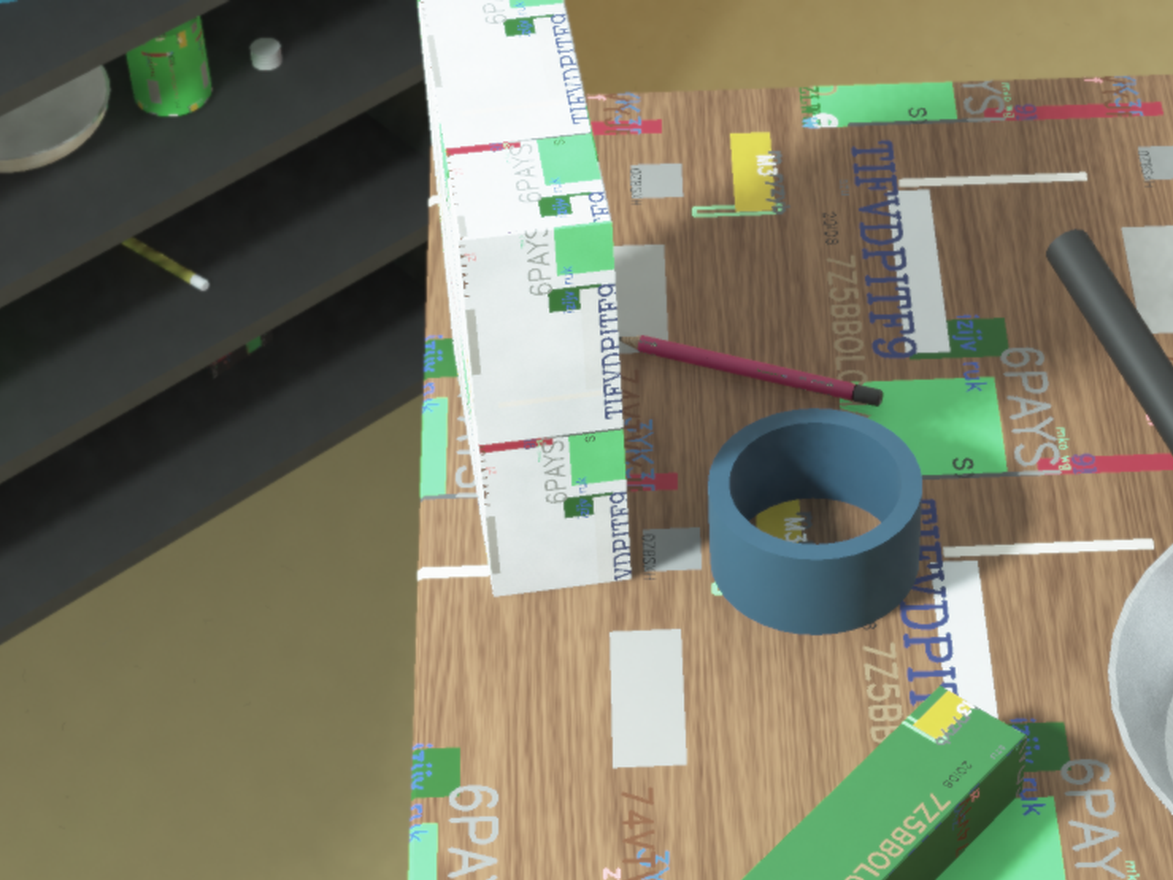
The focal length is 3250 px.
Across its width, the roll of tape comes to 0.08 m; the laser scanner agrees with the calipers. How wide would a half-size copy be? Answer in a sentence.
Going by the figure you gave, it's 0.04 m.
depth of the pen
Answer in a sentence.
That's 1.35 m.
